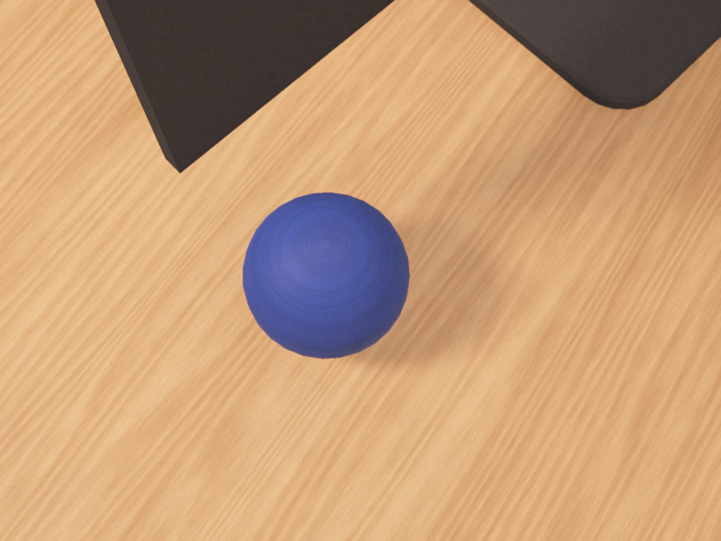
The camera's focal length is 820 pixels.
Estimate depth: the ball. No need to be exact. 30 cm
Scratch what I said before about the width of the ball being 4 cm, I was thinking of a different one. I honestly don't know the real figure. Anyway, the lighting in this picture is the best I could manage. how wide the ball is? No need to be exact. 6 cm
